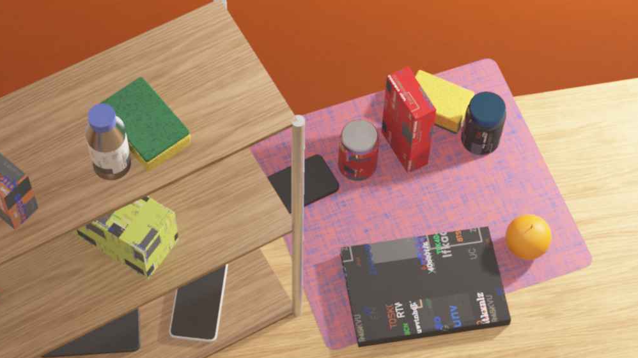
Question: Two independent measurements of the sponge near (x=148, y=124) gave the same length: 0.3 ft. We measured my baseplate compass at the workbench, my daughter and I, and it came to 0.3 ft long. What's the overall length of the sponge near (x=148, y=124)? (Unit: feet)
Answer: 0.3 ft.

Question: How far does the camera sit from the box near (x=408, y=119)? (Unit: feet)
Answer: 6.8 ft.

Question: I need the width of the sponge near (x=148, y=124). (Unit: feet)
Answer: 0.2 ft.

